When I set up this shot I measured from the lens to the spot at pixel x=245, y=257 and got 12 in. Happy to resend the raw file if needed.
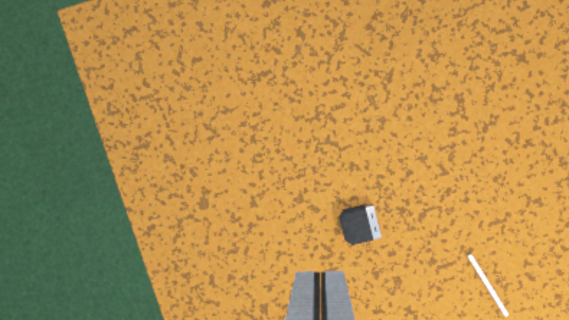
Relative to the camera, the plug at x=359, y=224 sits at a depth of 10.9 in.
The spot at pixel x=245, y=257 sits 12 in from the camera.
